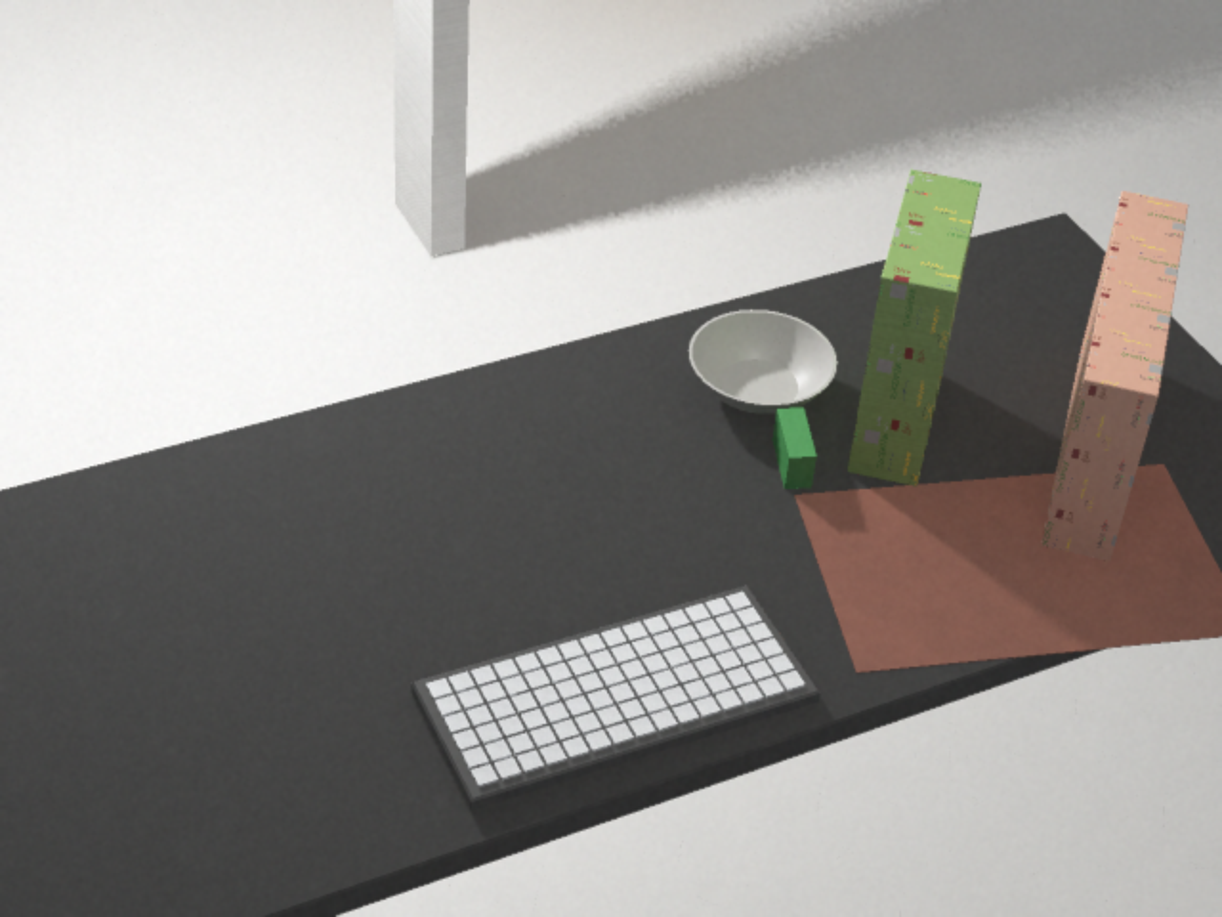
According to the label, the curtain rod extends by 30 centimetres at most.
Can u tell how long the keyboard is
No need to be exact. around 30 centimetres
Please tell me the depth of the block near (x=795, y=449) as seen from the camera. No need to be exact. around 199 centimetres
